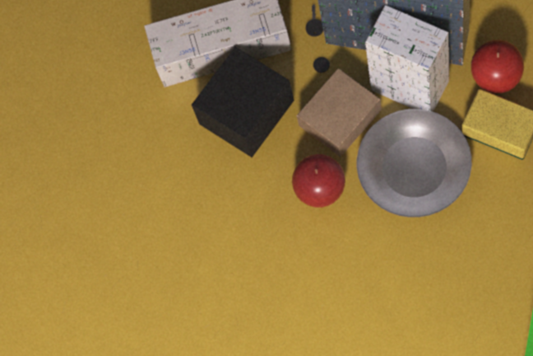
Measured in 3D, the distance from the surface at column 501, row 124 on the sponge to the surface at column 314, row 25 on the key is 0.3 meters.
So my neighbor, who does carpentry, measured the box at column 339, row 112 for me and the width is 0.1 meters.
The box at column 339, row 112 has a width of 0.1 meters.
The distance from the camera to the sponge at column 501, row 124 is 2.3 meters.
